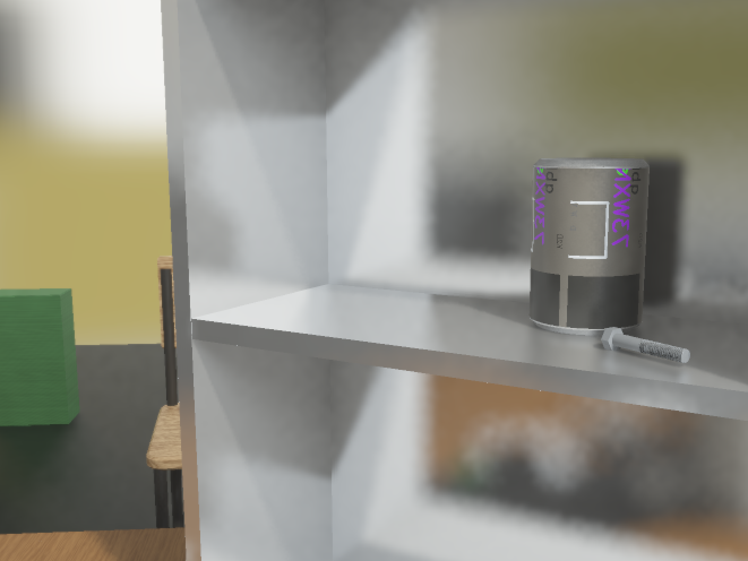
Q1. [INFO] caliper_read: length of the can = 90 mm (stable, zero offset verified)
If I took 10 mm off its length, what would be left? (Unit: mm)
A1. 80

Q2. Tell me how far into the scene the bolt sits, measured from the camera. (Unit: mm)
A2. 412

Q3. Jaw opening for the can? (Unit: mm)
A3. 59

